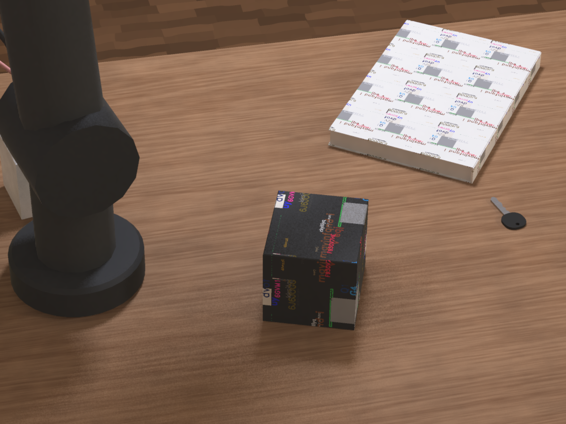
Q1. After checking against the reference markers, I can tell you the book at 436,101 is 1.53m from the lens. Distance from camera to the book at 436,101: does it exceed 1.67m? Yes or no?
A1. no

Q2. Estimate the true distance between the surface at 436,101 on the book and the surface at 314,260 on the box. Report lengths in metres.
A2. 0.3m

